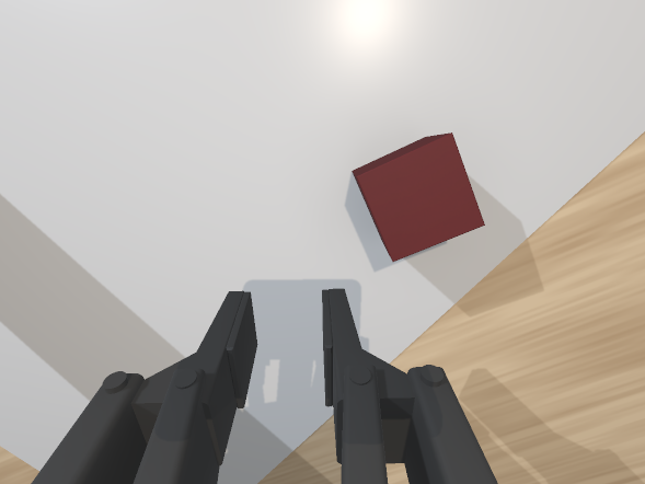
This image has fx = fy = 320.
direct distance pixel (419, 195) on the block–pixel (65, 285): 7.4 inches
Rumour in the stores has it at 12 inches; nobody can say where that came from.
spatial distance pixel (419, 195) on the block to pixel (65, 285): 7.4 inches
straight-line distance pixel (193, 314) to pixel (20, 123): 4.9 inches
